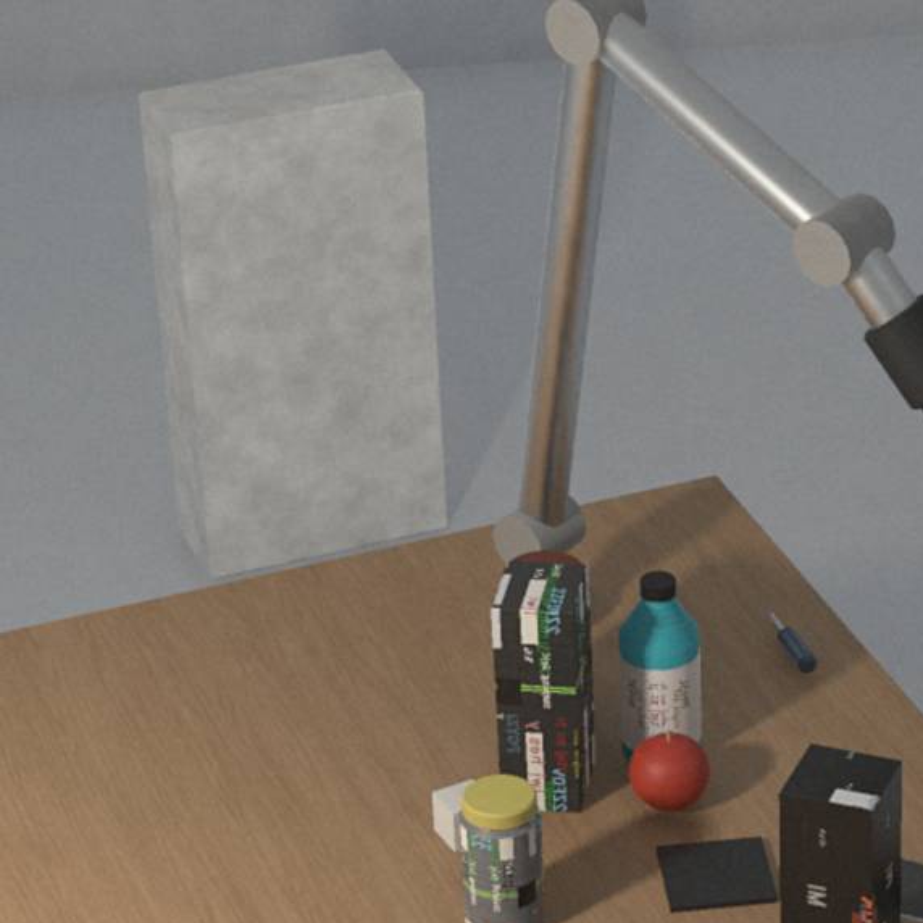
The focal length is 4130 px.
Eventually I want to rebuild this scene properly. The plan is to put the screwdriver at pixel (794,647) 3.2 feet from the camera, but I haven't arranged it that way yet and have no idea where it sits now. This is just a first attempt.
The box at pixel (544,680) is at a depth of 11 feet.
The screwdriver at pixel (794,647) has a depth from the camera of 11.8 feet.
